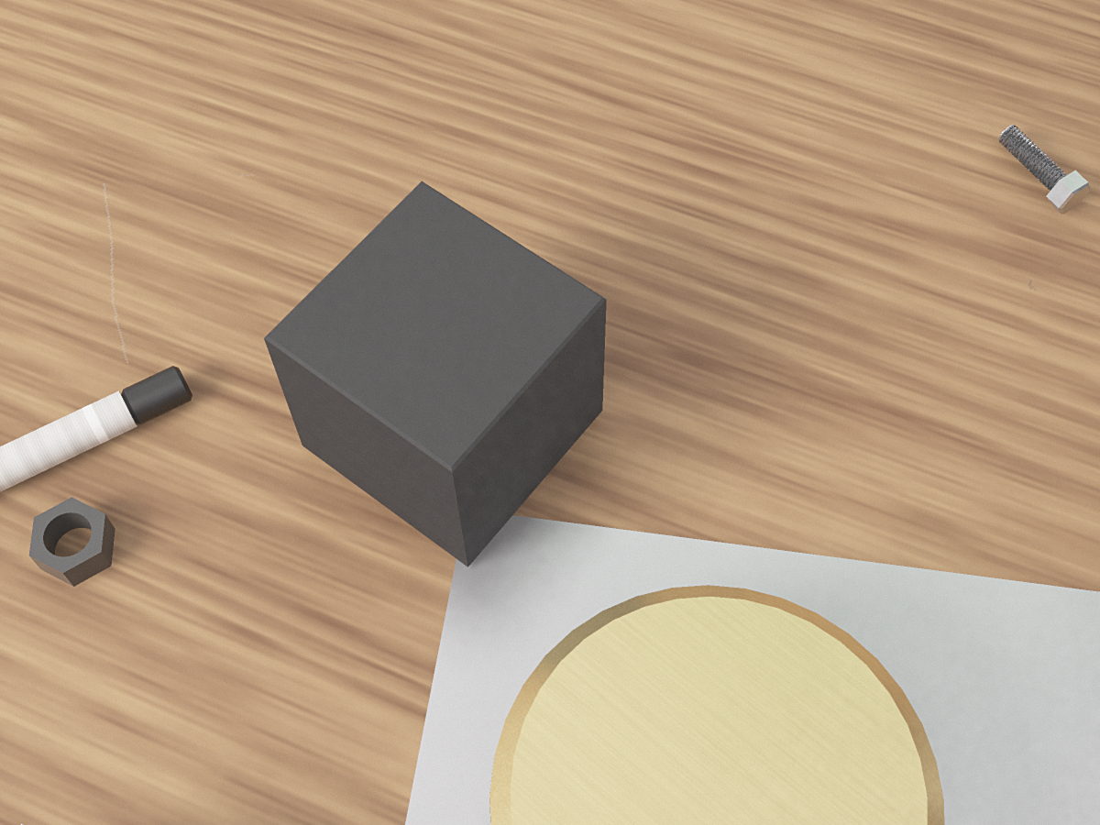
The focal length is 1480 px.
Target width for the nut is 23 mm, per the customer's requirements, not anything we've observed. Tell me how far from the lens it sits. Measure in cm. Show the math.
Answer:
Physical size ≈ 1.8 cm
Edges: (35, 562), (109, 521)
Size in pixels = √((109 − 35)² + (562 − 521)²) = 85 px
Distance = focal length × physical size / size in pixels = 1480 × 1.8 / 85 = 31.3 cm
